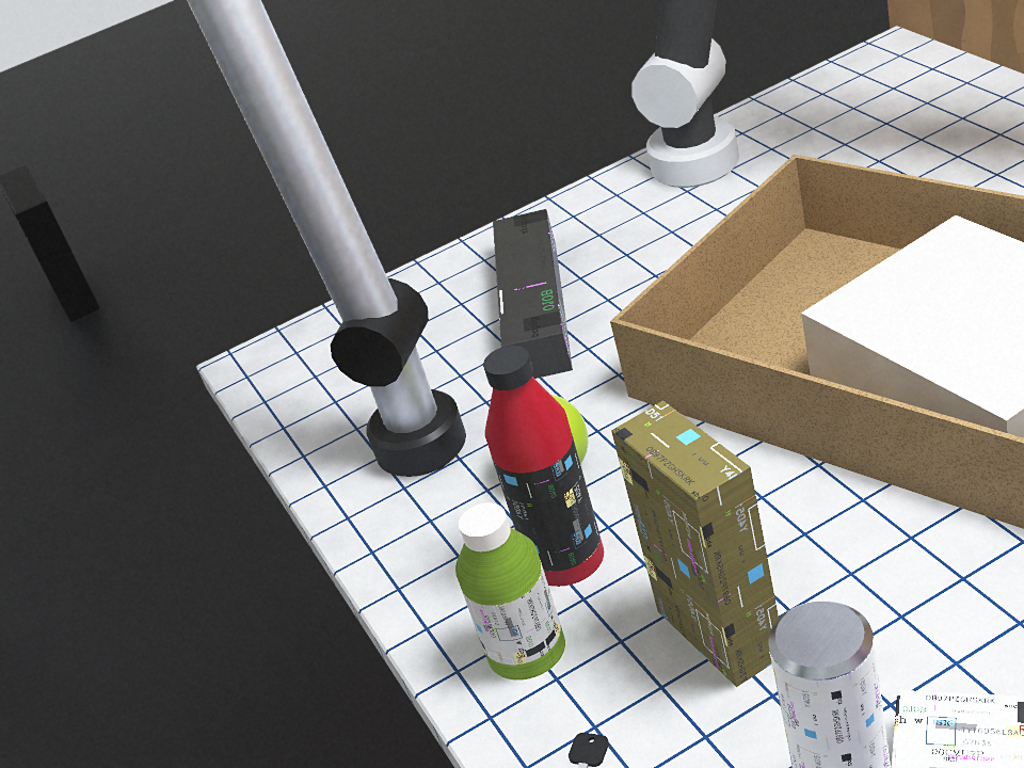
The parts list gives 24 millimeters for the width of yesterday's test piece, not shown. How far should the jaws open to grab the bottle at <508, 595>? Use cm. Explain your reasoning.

Depth ≈ 91.2 cm
Edges: (467, 604), (545, 578)
Apparent span = √((545 - 467)² + (604 - 578)²) = 82 px
Focal length ≈ 1450 px
Real span = depth · apparent span / focal length = 91.2 · 82 / 1450 = 5.2 cm
